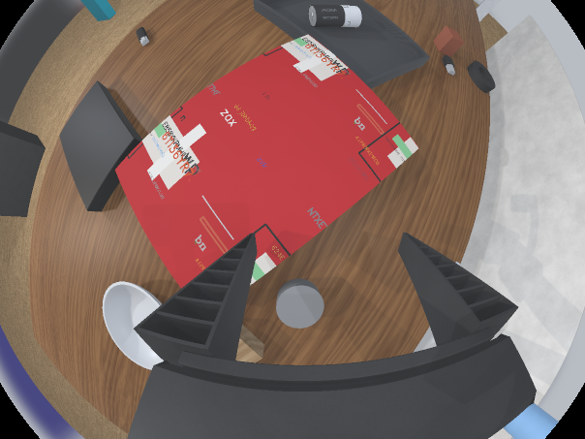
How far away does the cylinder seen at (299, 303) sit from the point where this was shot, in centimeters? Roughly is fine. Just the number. 16
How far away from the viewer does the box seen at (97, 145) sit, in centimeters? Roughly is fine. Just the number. 15
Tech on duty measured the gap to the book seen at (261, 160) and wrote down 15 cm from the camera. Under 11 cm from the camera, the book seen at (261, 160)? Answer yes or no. No
